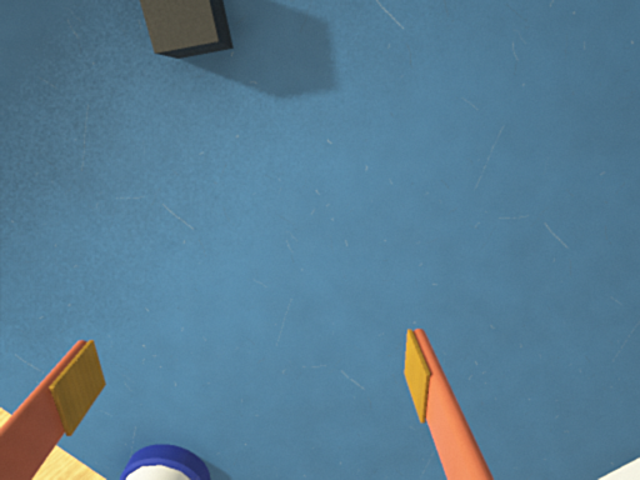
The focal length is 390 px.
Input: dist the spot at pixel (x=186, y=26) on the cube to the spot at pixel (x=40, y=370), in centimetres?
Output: 35
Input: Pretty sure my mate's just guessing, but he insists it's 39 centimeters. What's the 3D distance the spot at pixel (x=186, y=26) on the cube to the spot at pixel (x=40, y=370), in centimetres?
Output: 35
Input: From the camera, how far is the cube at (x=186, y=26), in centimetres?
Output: 24
